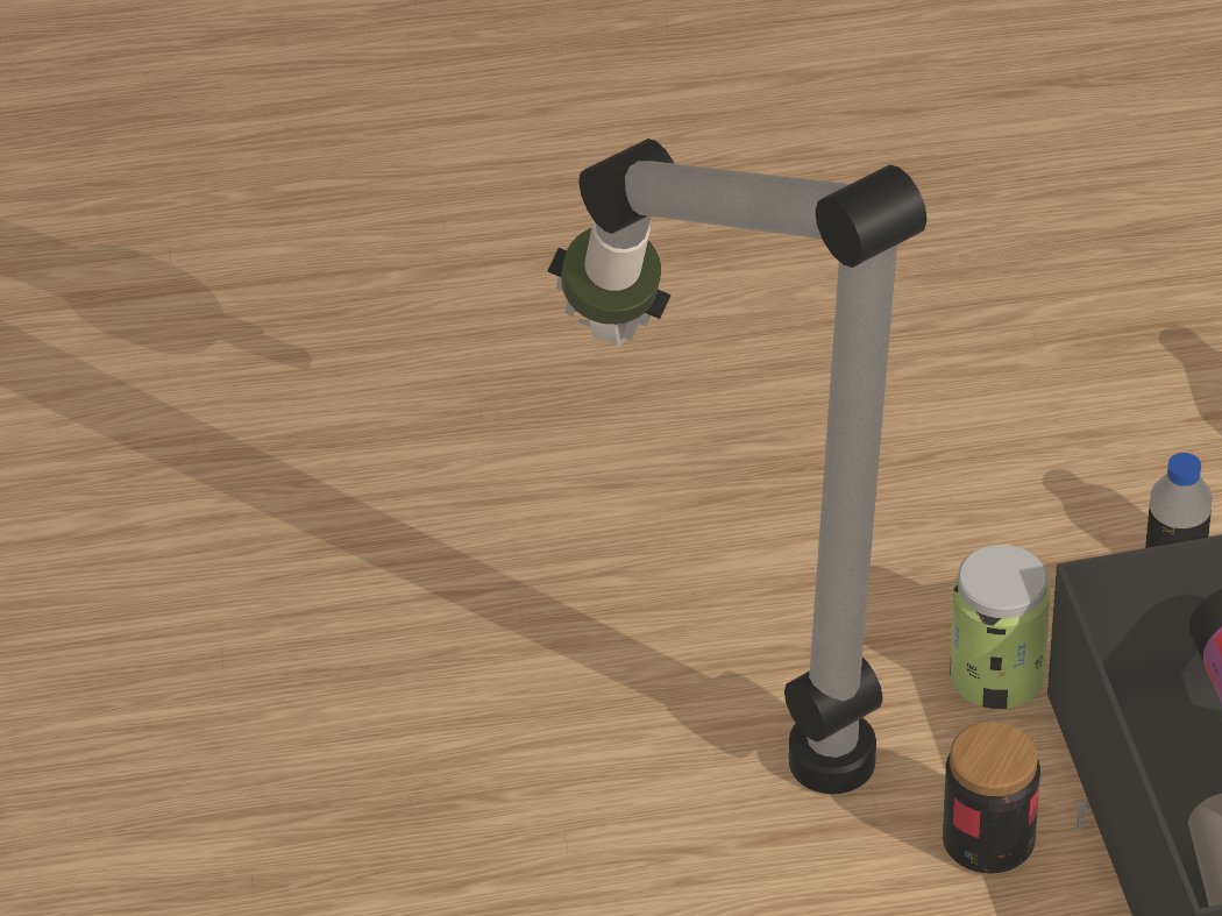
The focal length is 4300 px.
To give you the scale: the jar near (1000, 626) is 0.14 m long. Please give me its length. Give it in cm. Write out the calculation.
True span ≈ 14.0 cm (as stated)
There's nothing to calculate: the length is 14.0 cm.
